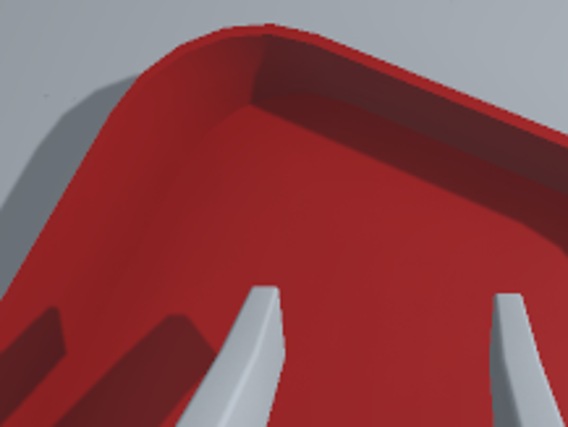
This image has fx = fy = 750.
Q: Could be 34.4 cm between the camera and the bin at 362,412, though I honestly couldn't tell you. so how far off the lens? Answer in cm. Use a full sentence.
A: The depth at the bin at 362,412 is 29.1 cm.
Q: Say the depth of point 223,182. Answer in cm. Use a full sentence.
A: The distance from the camera to point 223,182 is 33.3 cm.
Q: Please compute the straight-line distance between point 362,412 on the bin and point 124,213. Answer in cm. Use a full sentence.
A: Measured in 3D, the distance from point 362,412 on the bin to point 124,213 is 12.4 cm.
